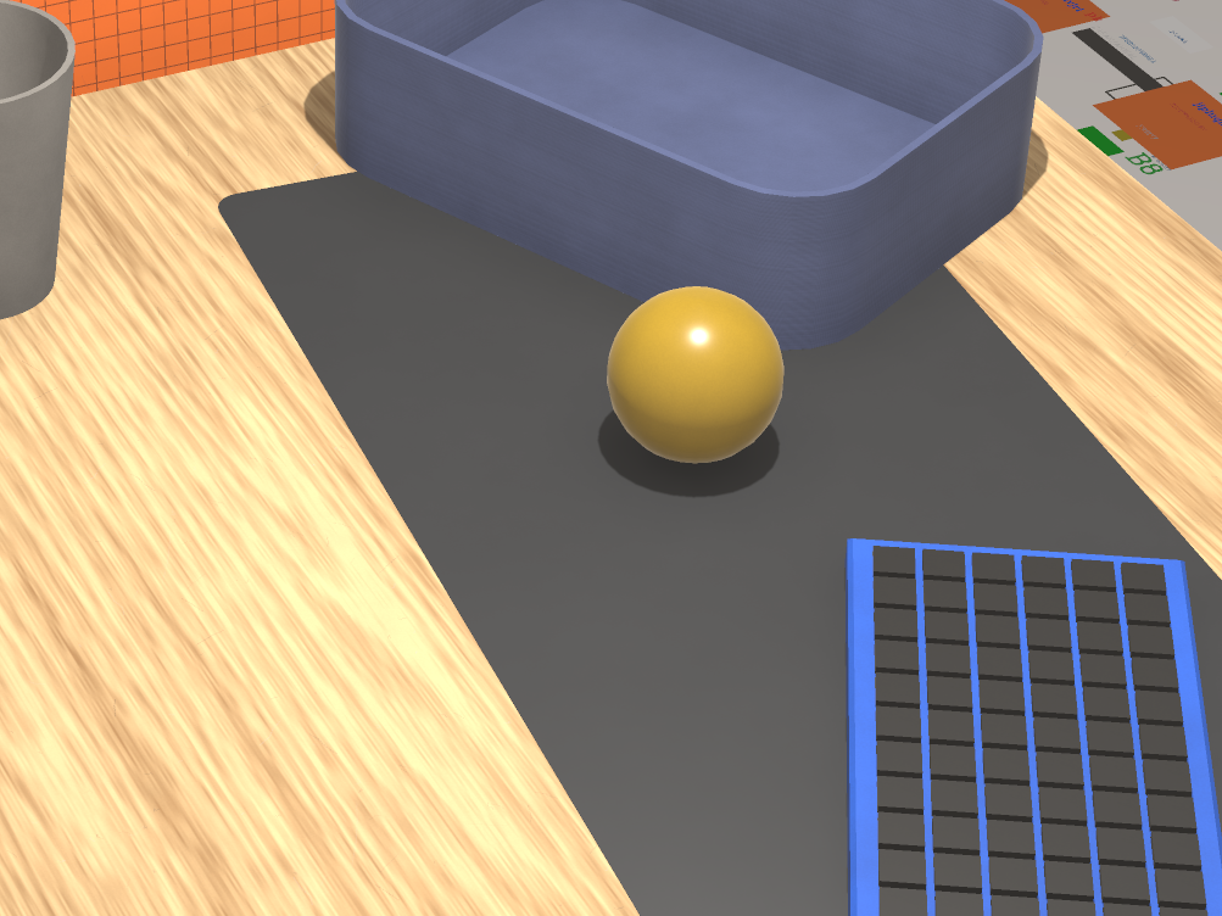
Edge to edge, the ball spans 0.07 meters.
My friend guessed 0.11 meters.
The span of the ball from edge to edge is 0.07 meters.
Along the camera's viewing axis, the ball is 1.38 meters out.
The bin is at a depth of 1.67 meters.
